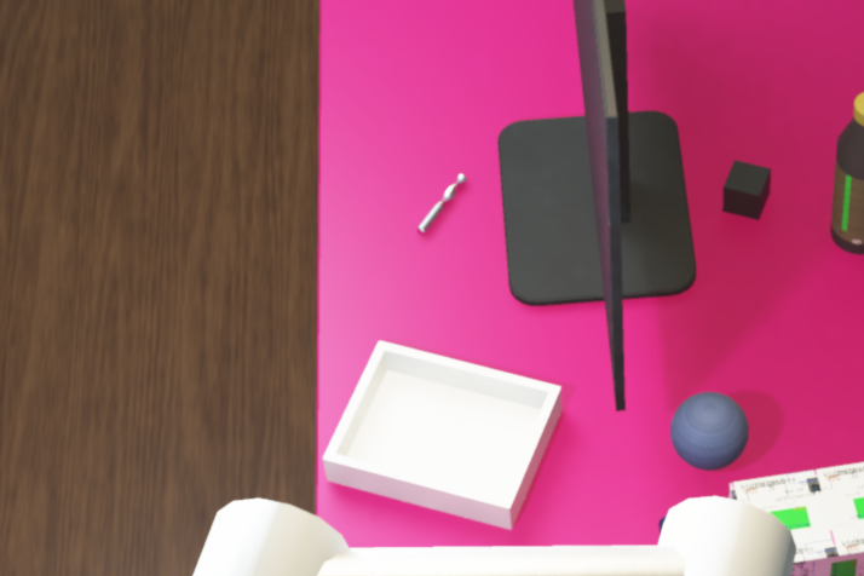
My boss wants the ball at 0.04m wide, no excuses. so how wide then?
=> 0.07m
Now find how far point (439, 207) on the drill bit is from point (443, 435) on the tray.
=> 0.25m
